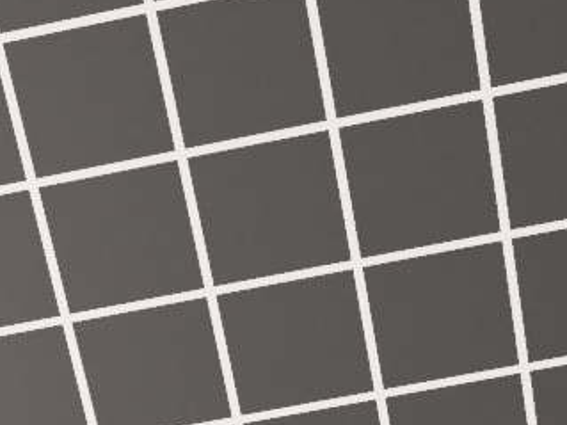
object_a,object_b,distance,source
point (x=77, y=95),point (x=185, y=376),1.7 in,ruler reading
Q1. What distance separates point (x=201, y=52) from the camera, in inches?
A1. Approx. 7.1 in

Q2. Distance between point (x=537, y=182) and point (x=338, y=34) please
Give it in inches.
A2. Approx. 1.3 in

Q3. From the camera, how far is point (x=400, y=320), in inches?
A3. Approx. 7.7 in

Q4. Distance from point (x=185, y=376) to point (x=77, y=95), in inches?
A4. 1.7 in

